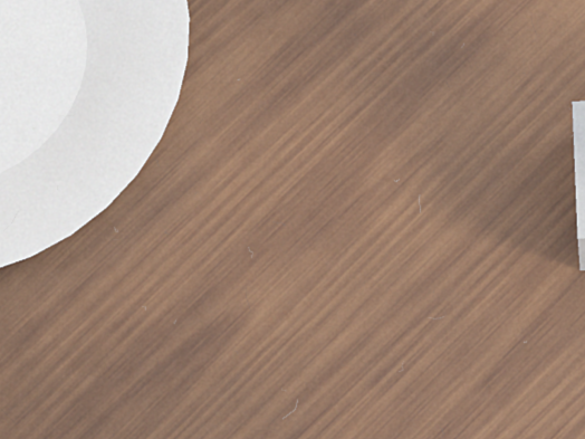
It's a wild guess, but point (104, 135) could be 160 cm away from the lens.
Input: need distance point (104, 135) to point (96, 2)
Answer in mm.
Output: Roughly 59 mm.
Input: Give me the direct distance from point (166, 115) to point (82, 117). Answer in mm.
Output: Roughly 36 mm.
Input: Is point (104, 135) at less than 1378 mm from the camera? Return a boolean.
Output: True
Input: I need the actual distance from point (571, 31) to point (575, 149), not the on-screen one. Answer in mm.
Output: Roughly 73 mm.
